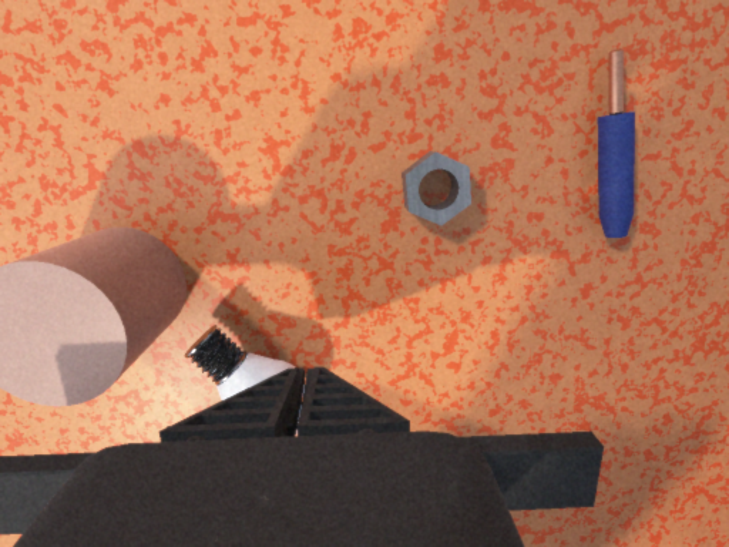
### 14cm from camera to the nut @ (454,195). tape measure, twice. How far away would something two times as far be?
28cm.

